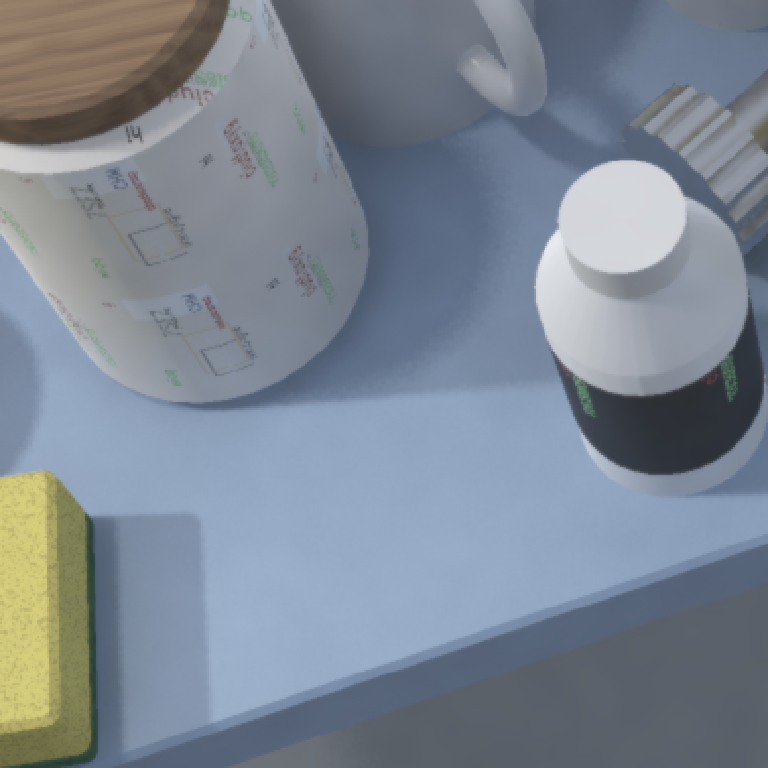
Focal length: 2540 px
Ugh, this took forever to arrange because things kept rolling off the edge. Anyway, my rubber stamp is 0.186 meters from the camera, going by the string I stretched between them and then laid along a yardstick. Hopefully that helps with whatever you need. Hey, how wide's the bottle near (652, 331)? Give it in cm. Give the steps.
Distance ≈ 61.3 cm
Edge pixels: (556, 359), (749, 295)
Apparent size = √((749 - 556)² + (359 - 295)²) = 203 px
True size = distance × apparent size / focal length = 61.3 × 203 / 2540 = 4.9 cm
